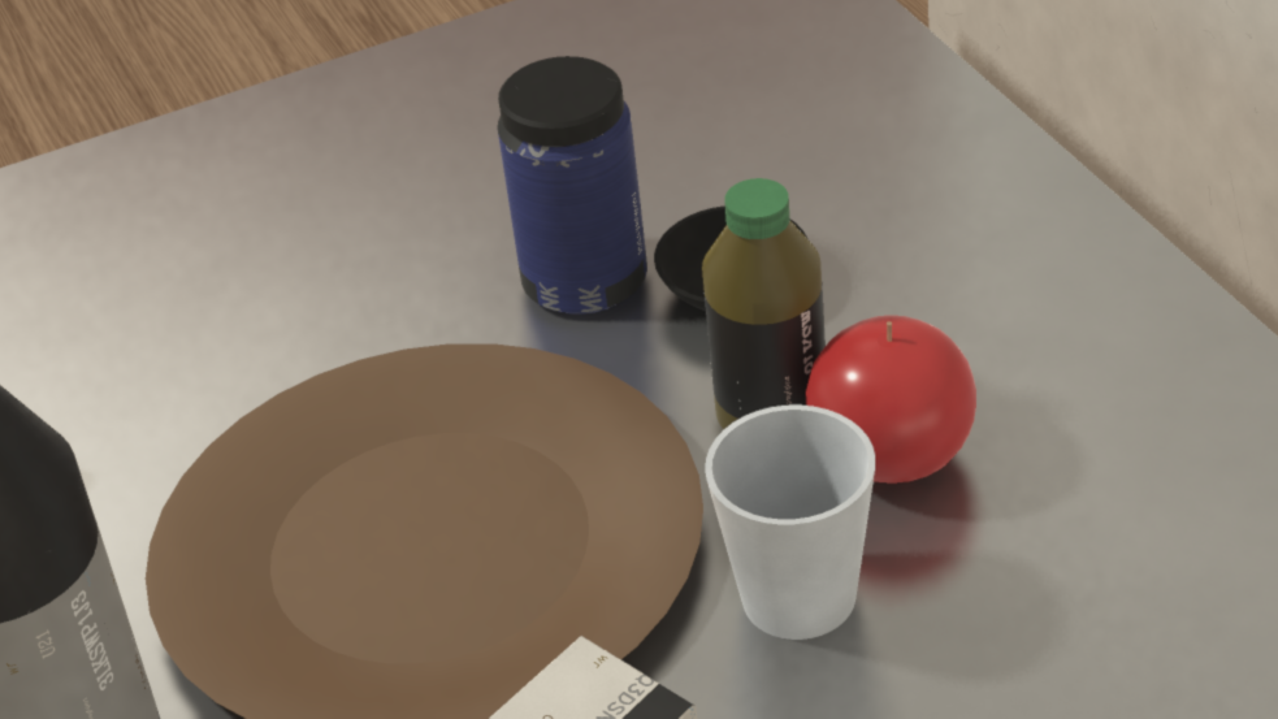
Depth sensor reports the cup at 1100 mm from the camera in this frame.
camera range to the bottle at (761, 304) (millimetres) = 1129
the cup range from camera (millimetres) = 1100
